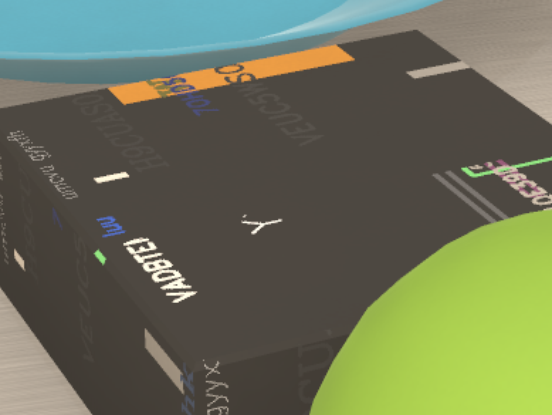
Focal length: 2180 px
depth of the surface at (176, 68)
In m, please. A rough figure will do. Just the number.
0.41
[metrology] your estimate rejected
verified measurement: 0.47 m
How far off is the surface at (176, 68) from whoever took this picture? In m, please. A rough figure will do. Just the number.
0.47
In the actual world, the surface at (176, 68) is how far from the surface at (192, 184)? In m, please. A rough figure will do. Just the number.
0.12
